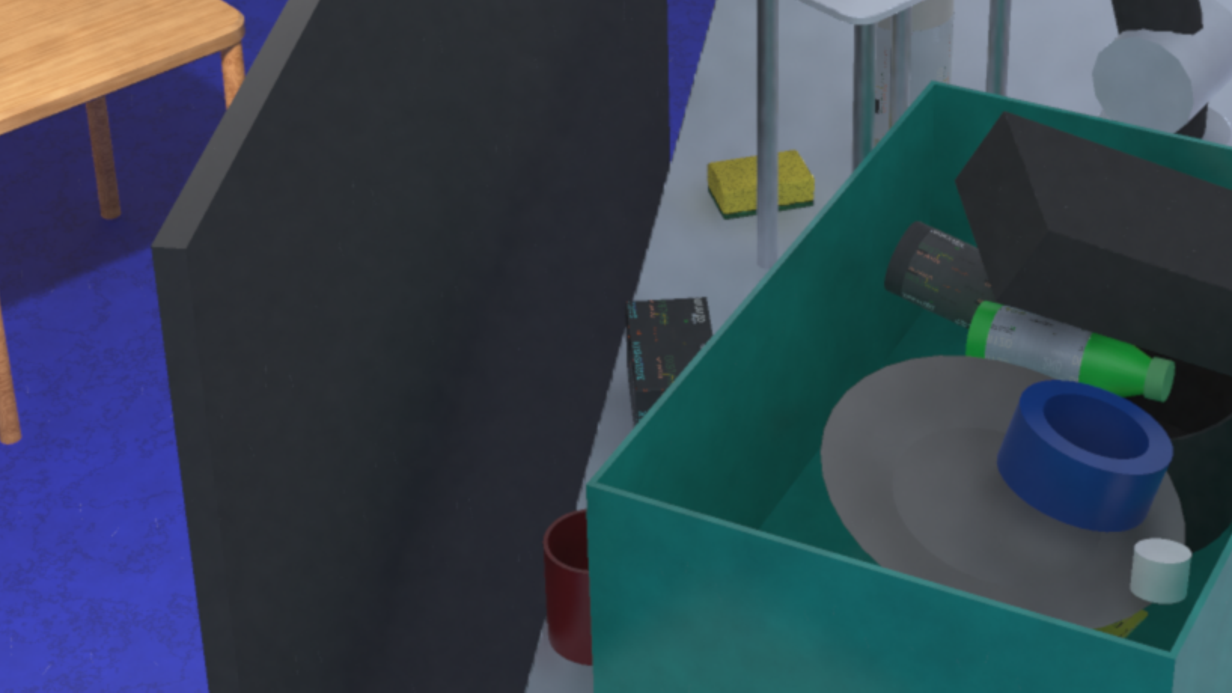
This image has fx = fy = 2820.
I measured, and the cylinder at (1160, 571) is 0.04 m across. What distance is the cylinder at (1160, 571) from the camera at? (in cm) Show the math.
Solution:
Actual size ≈ 4.0 cm (your figure)
Edge pixels: (1133, 568), (1187, 574)
Size in pixels = sqrt((1187 - 1133)^2 + (574 - 568)^2) = 54 px
Distance = focal length * actual size / size in pixels = 2820 * 4.0 / 54 = 208.9 cm
